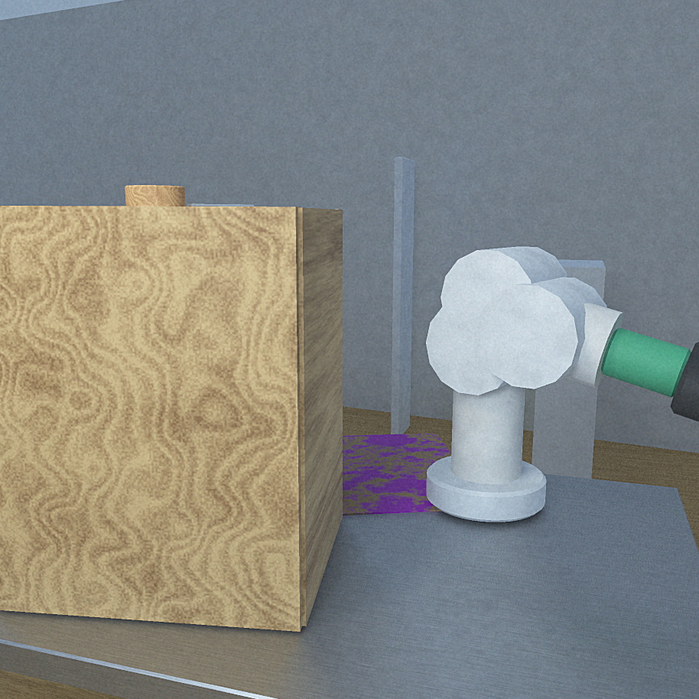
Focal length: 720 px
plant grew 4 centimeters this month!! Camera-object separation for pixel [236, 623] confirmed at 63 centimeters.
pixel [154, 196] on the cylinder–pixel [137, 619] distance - 39 centimeters
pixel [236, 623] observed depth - 63 centimeters
